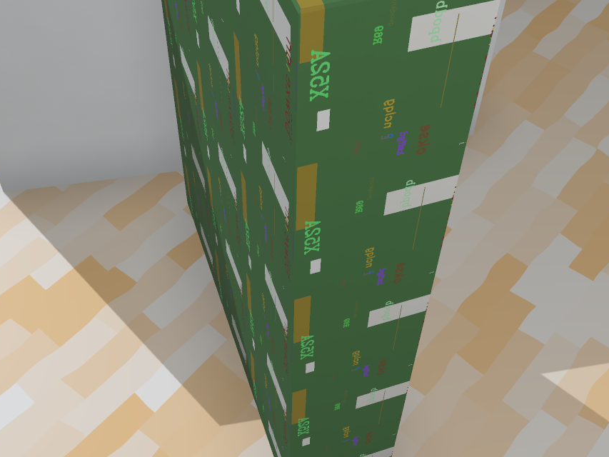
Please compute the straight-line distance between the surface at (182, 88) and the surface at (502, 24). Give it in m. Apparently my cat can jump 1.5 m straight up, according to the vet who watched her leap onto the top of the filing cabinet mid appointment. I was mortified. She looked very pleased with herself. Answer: 0.317 m
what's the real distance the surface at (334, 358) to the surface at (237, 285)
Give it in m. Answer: 0.095 m
